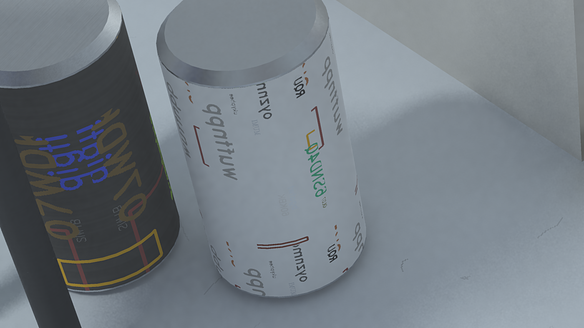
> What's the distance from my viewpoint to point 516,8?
69.5 centimetres.
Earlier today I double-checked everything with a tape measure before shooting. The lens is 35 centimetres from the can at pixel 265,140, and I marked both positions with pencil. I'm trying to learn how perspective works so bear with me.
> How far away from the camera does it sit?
35 centimetres.
